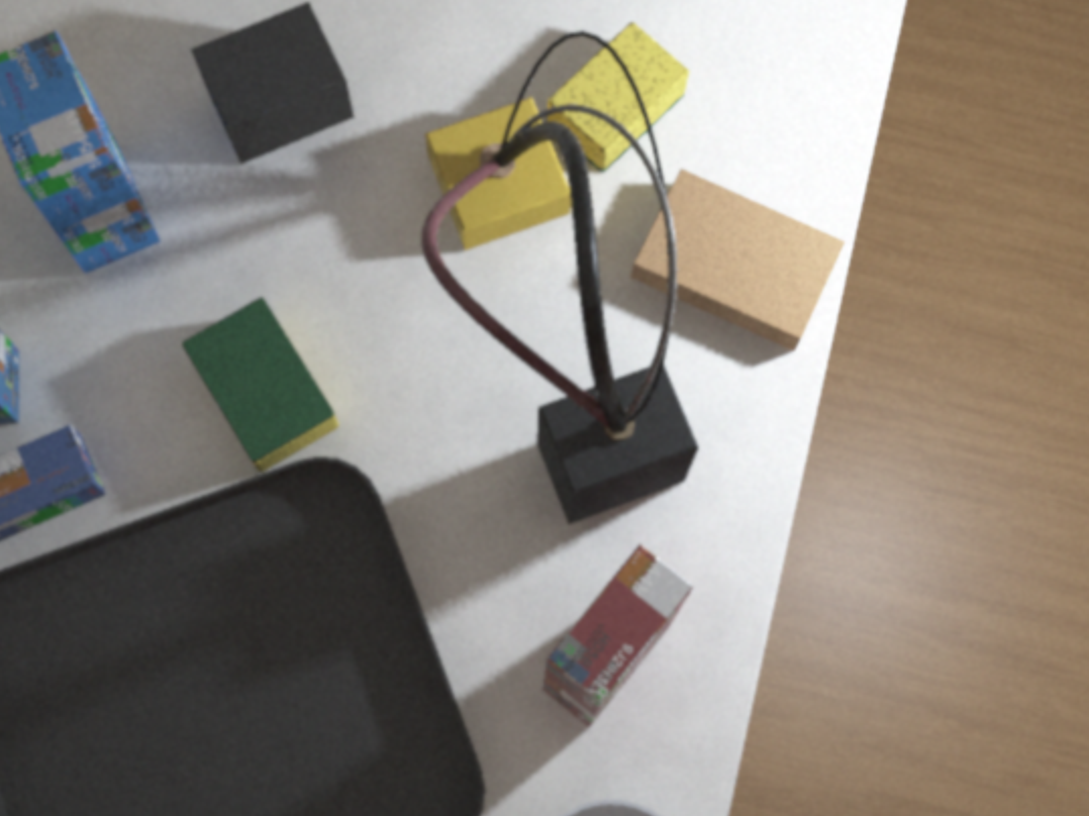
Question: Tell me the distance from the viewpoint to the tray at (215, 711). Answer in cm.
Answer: 112.8 centimetres

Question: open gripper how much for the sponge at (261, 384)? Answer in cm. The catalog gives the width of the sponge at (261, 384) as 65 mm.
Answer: 6.5 centimetres

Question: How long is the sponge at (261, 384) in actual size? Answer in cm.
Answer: 10.8 centimetres

